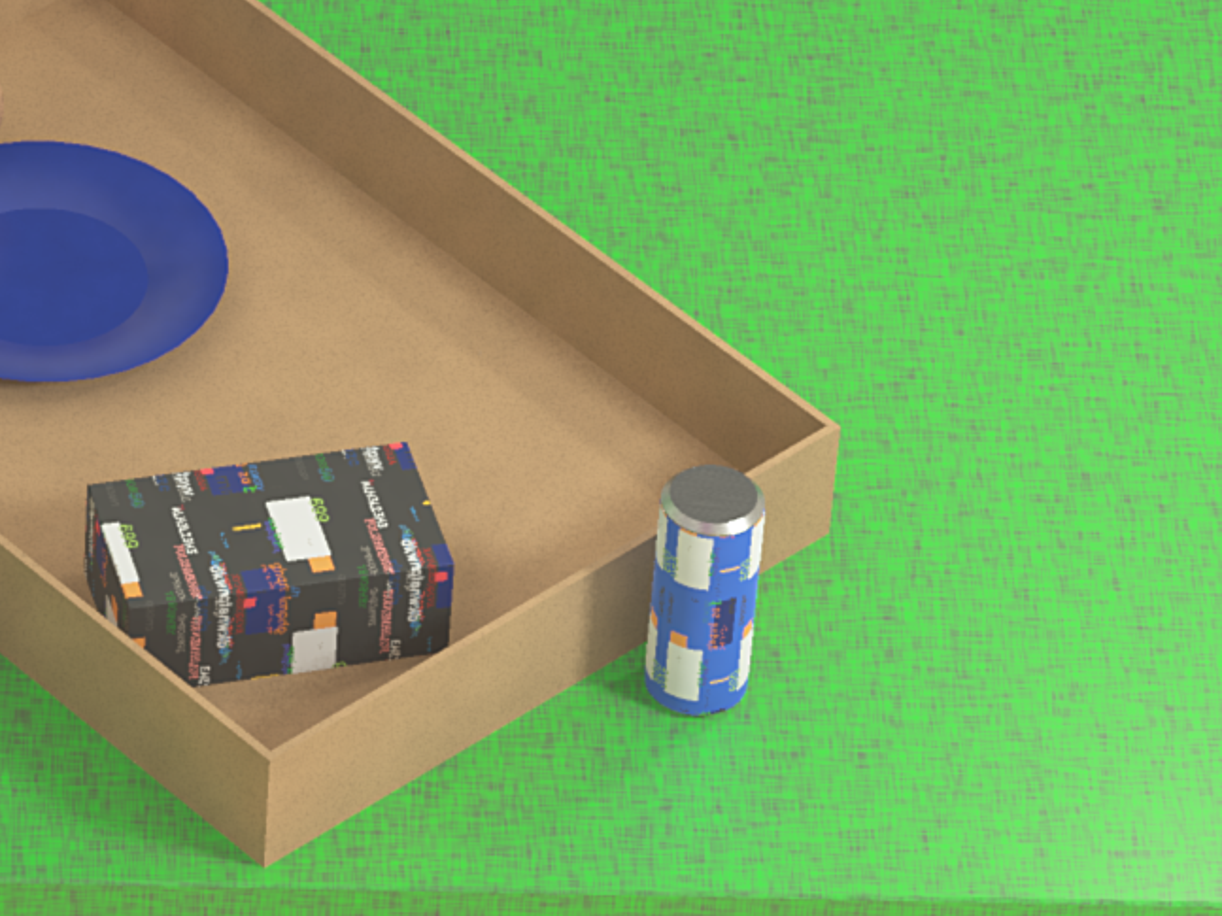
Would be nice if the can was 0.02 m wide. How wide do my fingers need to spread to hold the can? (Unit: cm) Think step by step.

Depth ≈ 455.1 cm
Edge pixels: (654, 585), (754, 594)
Size in pixels = √((754 - 654)² + (594 - 585)²) = 100 px
Focal length ≈ 8920 px
True size = depth · size in pixels / focal length = 455.1 · 100 / 8920 = 5.1 cm
